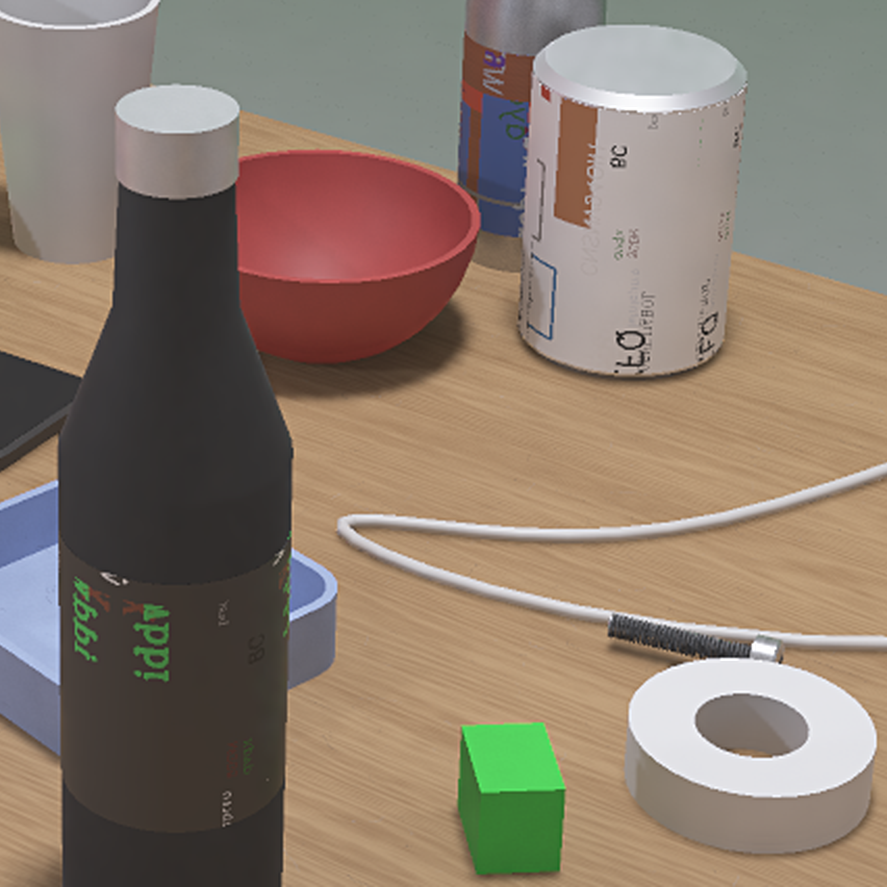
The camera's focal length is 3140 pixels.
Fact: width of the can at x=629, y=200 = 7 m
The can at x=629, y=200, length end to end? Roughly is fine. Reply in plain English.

Maybe 13 centimeters.

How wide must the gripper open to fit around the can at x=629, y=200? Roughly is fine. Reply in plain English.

It looks closer to 7 centimeters, so I'd double-check that 7 m.

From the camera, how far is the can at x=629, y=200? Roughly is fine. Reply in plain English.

I'd say 108 centimeters.

